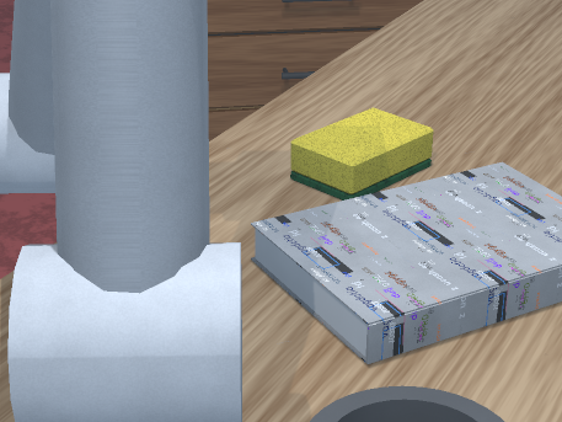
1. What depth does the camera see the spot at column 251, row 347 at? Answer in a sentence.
The distance from the camera to the spot at column 251, row 347 is 631 millimetres.
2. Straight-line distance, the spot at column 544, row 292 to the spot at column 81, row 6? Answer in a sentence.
The direct distance between the spot at column 544, row 292 and the spot at column 81, row 6 works out to 348 millimetres.
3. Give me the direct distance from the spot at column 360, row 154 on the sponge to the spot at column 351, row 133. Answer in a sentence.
A straight line from the spot at column 360, row 154 on the sponge to the spot at column 351, row 133 would be 36 millimetres long.
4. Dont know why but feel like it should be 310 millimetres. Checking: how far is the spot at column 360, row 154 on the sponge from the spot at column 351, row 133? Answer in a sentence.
The Euclidean distance from the spot at column 360, row 154 on the sponge to the spot at column 351, row 133 measures 36 millimetres.
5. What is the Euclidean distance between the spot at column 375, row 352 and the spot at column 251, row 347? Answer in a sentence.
Taking depth into account, the spot at column 375, row 352 and the spot at column 251, row 347 are 66 millimetres apart.
